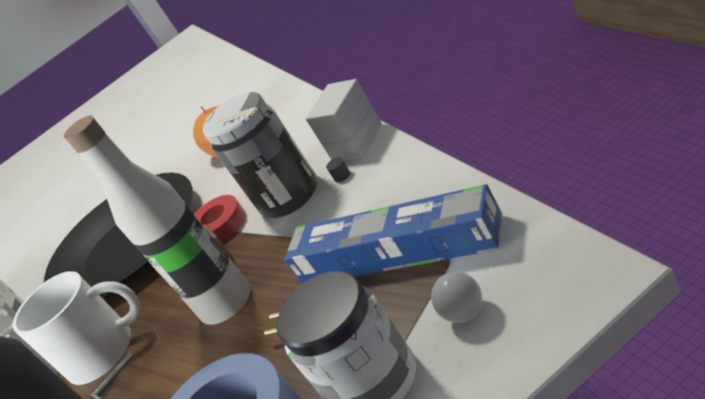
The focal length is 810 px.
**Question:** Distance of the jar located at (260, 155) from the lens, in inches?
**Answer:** 33 in

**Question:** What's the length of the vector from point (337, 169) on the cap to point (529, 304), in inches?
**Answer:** 12 in

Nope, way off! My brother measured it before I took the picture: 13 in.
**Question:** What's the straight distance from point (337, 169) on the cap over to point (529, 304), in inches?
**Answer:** 13 in

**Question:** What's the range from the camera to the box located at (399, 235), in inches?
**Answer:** 29 in

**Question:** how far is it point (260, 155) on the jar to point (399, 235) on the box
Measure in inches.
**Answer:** 9 in

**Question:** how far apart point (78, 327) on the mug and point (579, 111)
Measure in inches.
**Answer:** 64 in

